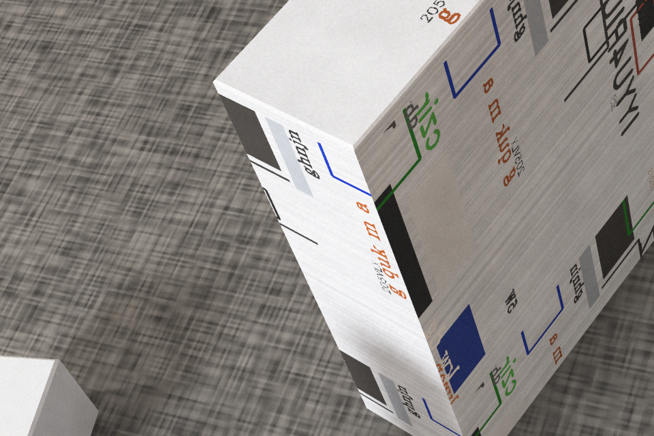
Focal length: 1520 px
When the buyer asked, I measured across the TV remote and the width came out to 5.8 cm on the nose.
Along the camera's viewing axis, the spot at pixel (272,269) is 69.9 cm out.
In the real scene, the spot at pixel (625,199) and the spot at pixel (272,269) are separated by 17.1 cm, point to point.
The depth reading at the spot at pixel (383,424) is 63.6 cm.
